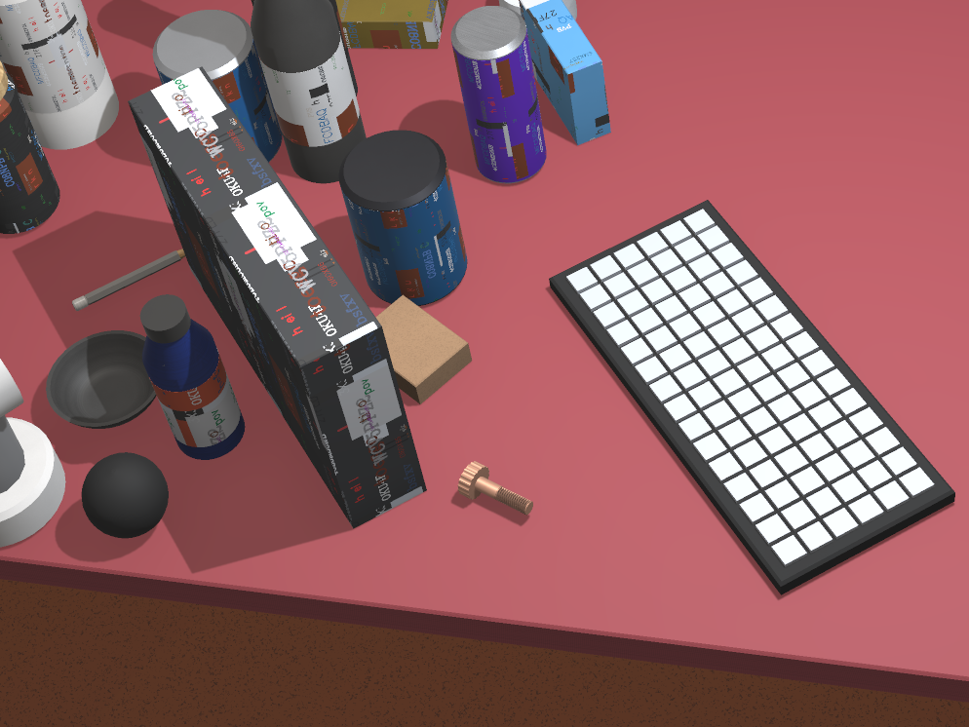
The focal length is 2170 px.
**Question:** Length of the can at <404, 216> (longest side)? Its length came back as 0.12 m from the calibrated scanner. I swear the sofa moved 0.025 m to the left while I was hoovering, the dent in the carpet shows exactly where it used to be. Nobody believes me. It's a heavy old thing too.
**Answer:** 0.12 m.

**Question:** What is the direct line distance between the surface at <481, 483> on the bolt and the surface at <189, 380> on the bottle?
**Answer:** 0.19 m.

